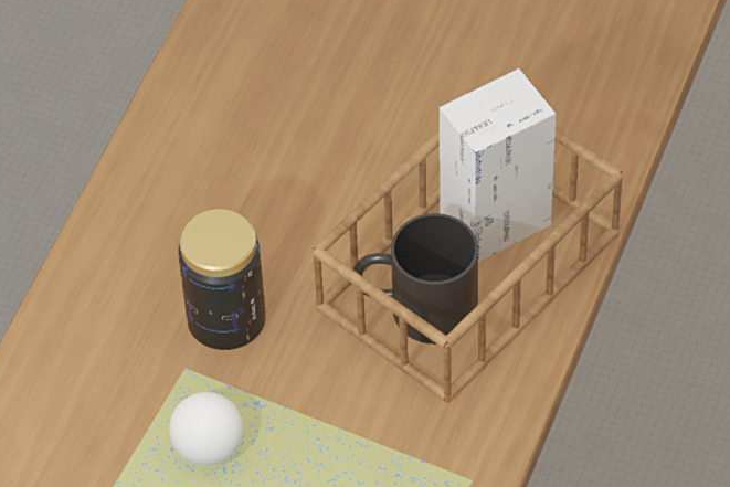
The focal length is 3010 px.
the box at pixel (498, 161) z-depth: 2.7 metres.
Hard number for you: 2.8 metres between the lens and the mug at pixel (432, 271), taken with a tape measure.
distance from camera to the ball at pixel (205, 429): 2.6 metres.
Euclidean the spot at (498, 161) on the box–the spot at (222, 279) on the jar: 0.3 metres.
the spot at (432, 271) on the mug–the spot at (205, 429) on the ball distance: 0.3 metres.
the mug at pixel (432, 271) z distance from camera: 2.8 metres.
